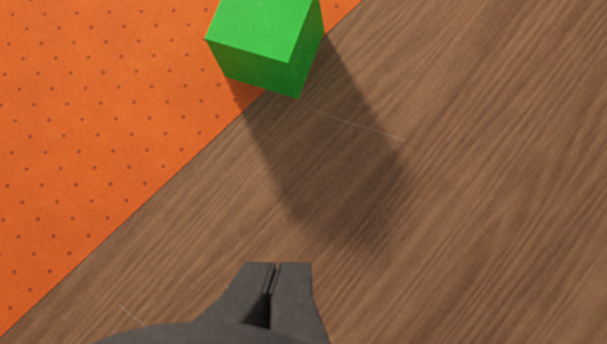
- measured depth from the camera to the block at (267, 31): 23.7cm
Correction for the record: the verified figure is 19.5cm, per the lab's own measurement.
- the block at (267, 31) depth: 19.5cm
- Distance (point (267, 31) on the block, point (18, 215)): 9.8cm
